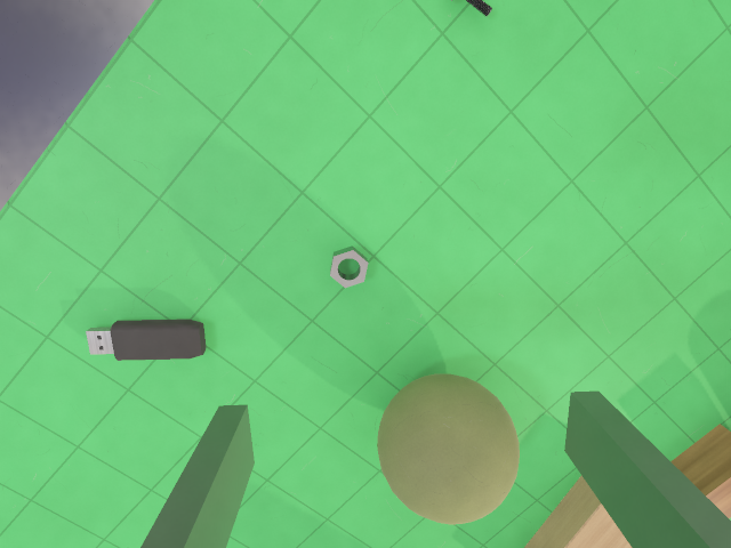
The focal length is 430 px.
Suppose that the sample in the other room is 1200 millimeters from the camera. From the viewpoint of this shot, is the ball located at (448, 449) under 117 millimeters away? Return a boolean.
false
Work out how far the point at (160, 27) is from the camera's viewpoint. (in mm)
The depth is 170 millimeters.
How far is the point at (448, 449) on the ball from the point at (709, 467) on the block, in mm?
roughly 177 millimeters
